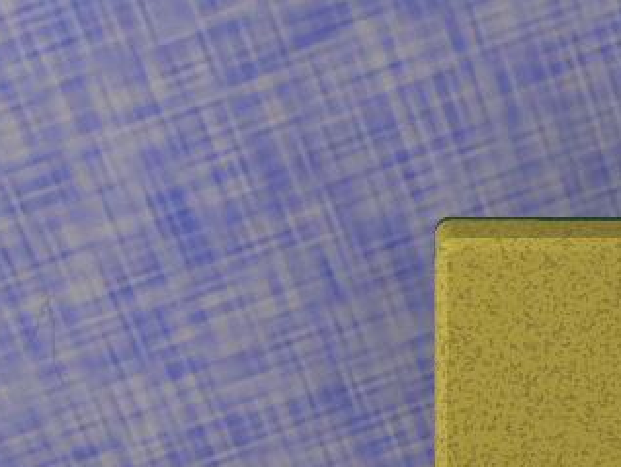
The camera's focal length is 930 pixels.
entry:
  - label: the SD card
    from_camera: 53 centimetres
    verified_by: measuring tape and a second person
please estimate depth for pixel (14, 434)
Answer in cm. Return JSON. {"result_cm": 21.8}
